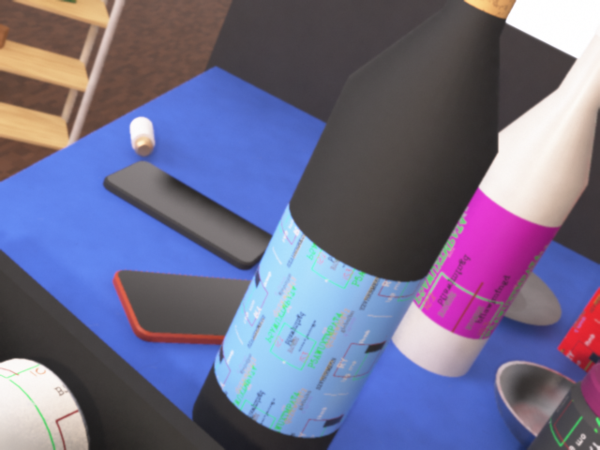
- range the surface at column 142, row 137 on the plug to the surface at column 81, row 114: 128 cm
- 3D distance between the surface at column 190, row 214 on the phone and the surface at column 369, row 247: 32.7 cm
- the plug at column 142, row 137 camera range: 81.8 cm
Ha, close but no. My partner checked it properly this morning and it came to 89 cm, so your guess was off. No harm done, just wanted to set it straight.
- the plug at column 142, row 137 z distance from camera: 89 cm
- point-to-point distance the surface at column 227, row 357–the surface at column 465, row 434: 24.9 cm
